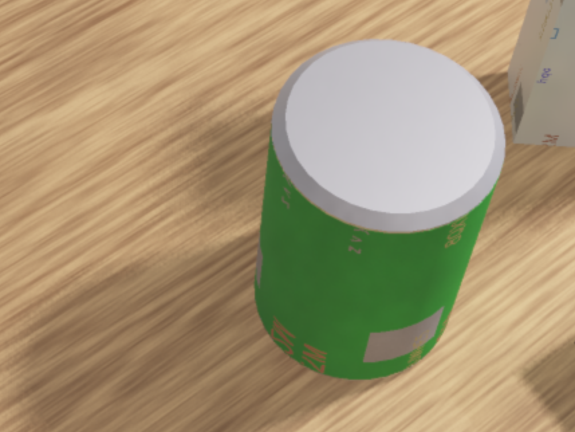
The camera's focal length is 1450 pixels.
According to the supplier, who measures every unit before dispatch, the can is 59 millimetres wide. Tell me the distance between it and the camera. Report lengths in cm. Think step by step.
True span = 5.9 cm (as stated)
Edge pixels: (265, 174), (474, 244)
Span in pixels = √((474 − 265)² + (244 − 174)²) = 220 px
Depth = focal length × true span / span in pixels = 1450 × 5.9 / 220 = 38.9 cm
